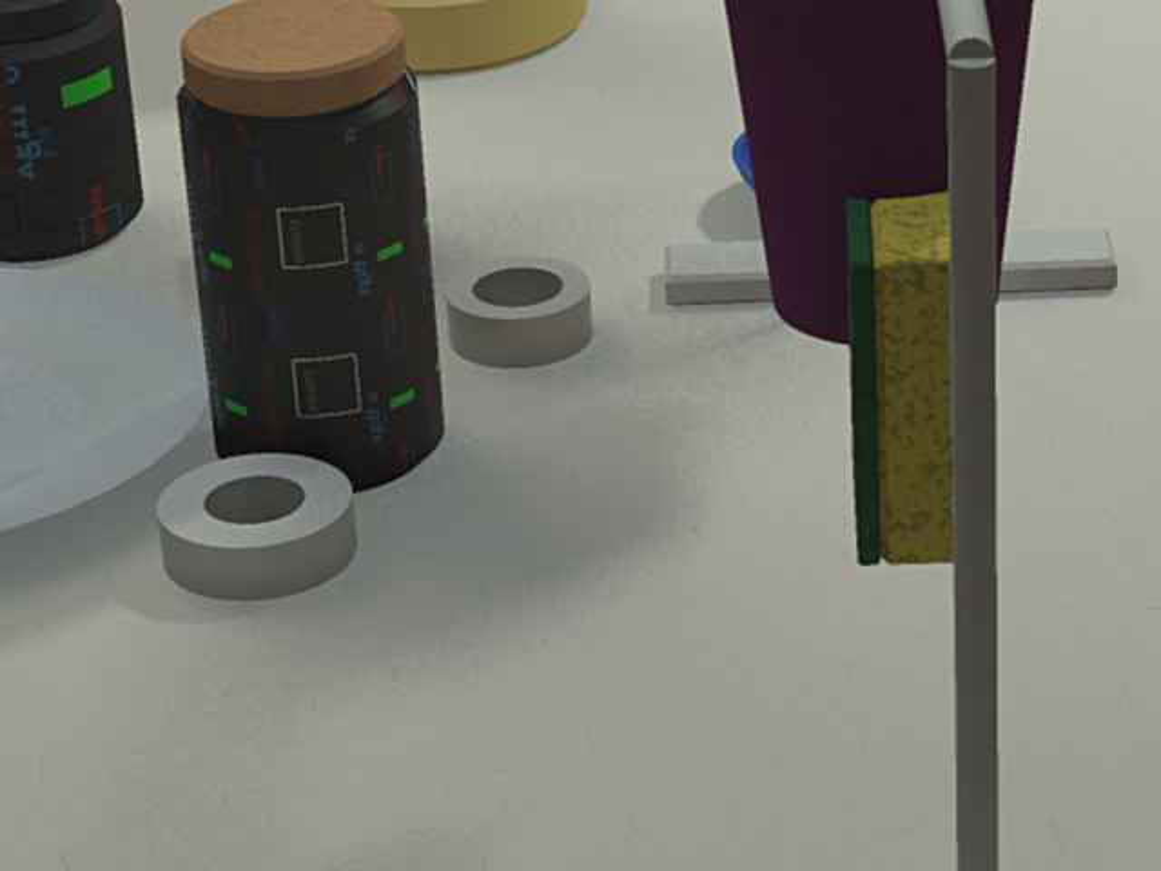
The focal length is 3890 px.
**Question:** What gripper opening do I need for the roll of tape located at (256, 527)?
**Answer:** About 2.4 inches

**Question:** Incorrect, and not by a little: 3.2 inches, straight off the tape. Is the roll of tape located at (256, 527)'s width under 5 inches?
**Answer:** Yep

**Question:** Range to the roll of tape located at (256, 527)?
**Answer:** About 64.5 inches

